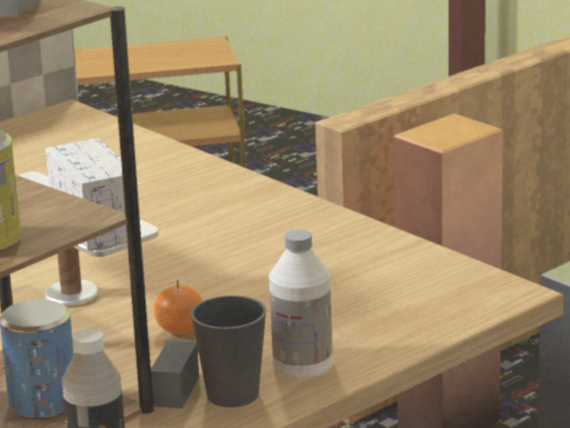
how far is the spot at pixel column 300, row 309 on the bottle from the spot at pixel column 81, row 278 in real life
The distance is about 1.3 feet.
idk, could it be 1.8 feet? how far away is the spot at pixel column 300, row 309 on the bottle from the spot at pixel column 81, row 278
I'd say 1.3 feet.
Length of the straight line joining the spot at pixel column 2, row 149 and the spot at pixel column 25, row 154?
Around 3 feet, point to point.
